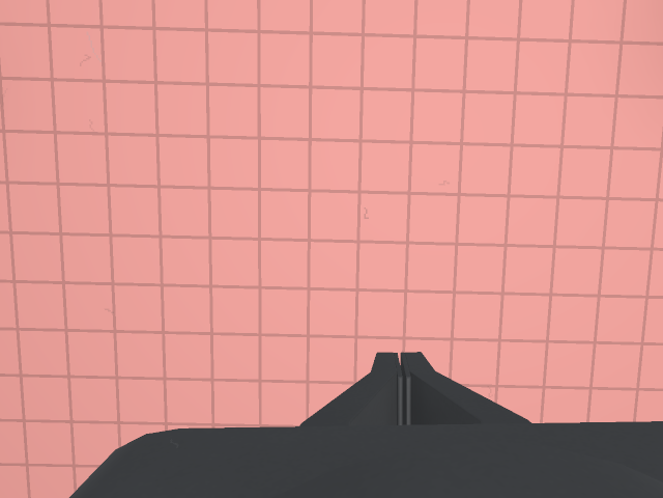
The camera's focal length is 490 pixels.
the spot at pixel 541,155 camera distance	20 cm.
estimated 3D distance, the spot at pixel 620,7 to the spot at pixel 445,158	9 cm.
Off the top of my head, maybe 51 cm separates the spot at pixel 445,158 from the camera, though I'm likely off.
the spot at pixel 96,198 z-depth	22 cm.
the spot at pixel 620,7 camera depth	19 cm.
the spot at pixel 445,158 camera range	21 cm.
